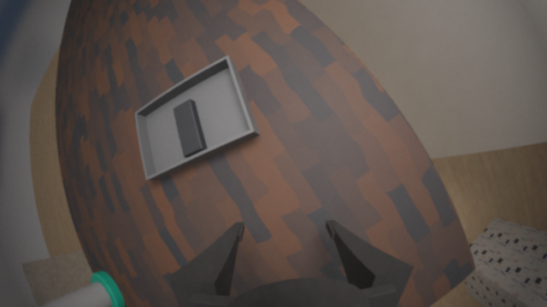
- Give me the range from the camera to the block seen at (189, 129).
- The range from the camera to the block seen at (189, 129) is 21.5 centimetres.
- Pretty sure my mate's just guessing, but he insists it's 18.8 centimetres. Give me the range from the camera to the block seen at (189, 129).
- The distance between the lens and the block seen at (189, 129) is 21.5 centimetres.
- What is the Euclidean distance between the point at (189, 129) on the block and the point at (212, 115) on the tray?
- Measured in 3D, the distance from the point at (189, 129) on the block to the point at (212, 115) on the tray is 3 centimetres.
